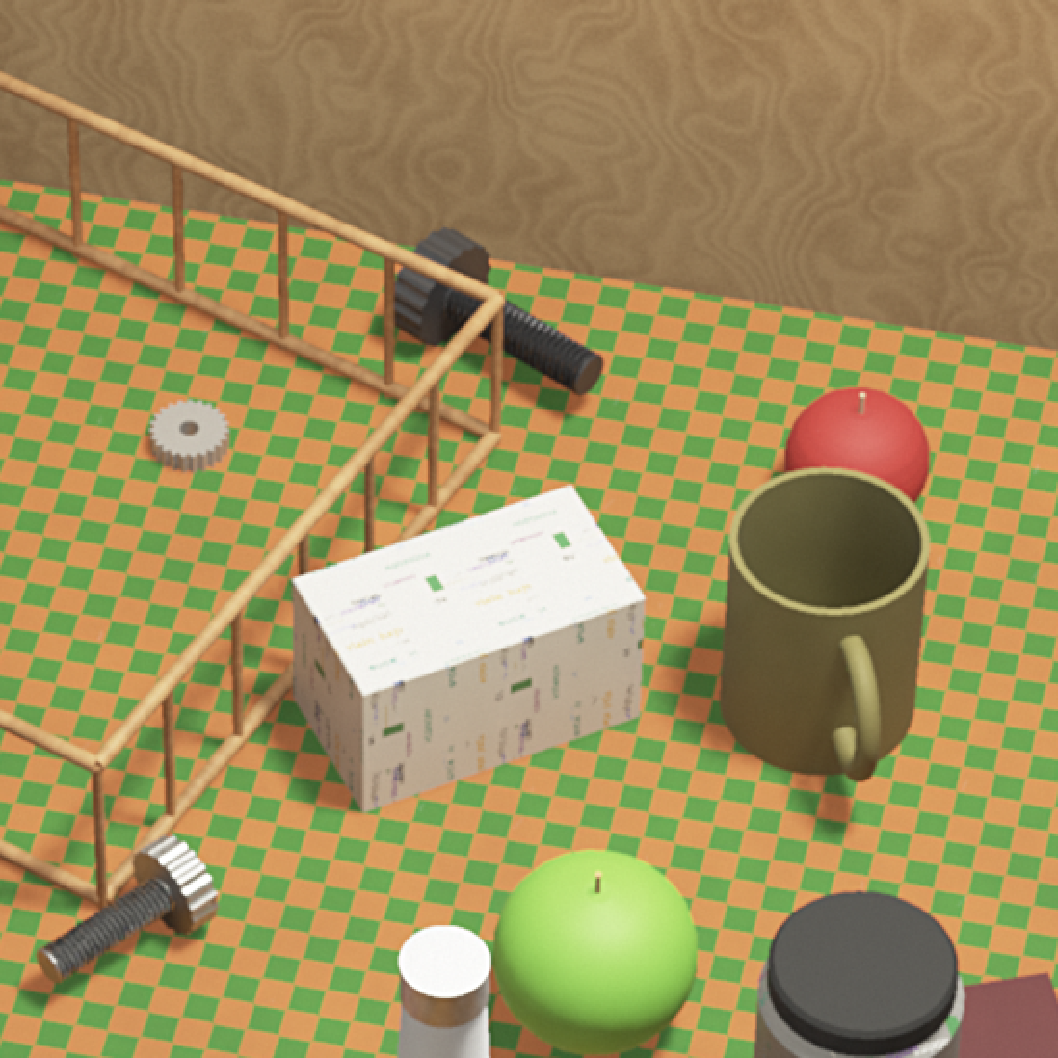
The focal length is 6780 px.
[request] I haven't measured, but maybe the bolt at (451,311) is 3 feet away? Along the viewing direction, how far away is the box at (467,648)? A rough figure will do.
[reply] ~9 feet
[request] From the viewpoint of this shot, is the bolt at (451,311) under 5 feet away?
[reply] No
